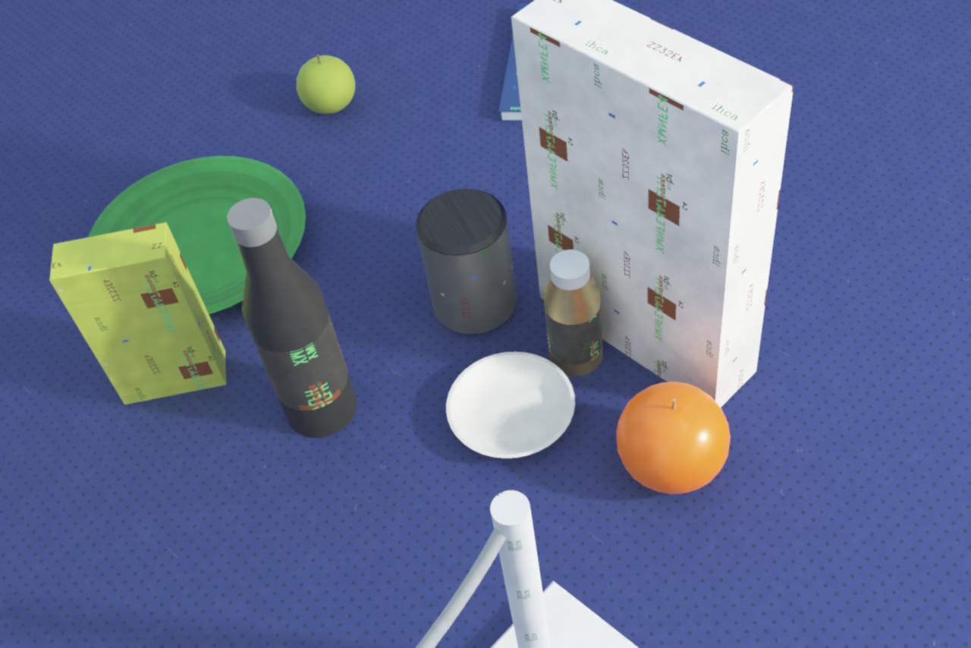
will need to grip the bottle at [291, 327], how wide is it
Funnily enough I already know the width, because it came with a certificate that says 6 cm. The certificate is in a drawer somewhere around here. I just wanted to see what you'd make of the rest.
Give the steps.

Actual span: about 6.0 cm (as stated)
Answer: 6.0 cm
